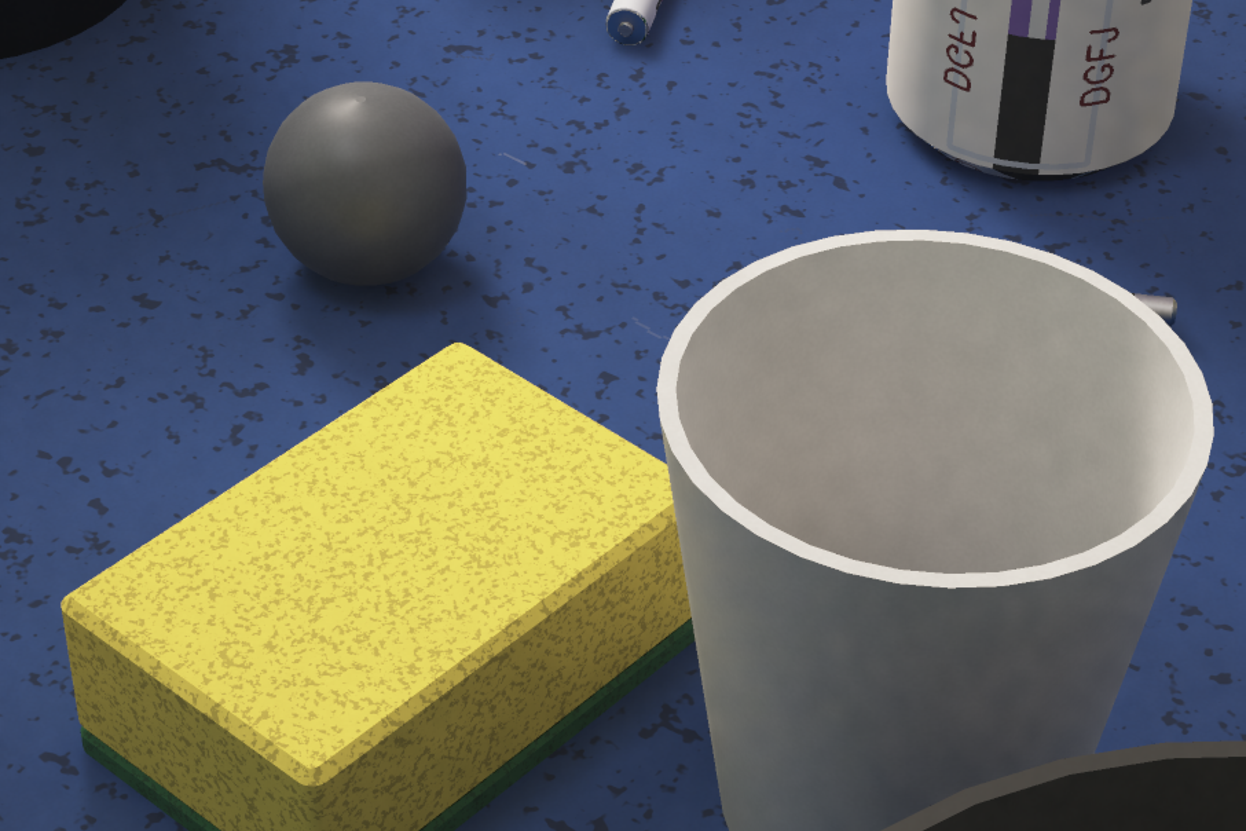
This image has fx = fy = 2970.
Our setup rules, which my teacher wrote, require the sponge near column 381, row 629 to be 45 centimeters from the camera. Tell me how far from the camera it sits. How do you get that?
Actual size ≈ 7.2 cm
Edge pixels: (264, 466), (513, 782)
Size in pixels = √((513 − 264)² + (782 − 466)²) = 402 px
Distance from the camera = focal length × actual size ÷ size in pixels = 2970 × 7.2 ÷ 402 = 53.2 cm
